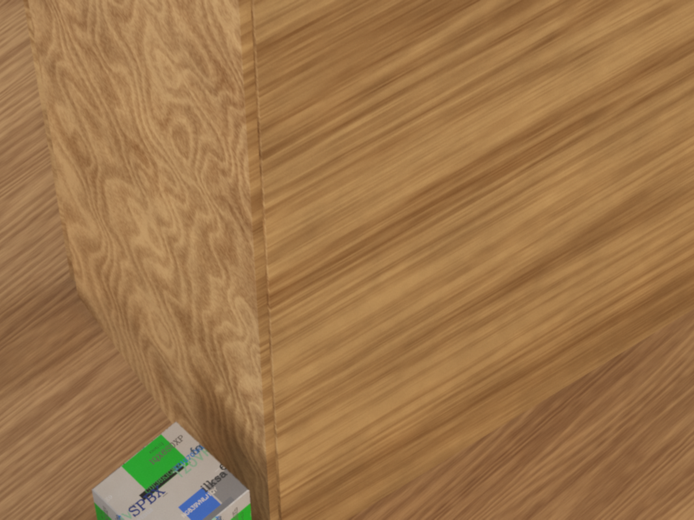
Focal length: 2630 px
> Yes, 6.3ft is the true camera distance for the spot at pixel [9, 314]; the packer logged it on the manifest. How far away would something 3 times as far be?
18.9ft
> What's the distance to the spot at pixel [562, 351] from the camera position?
6ft
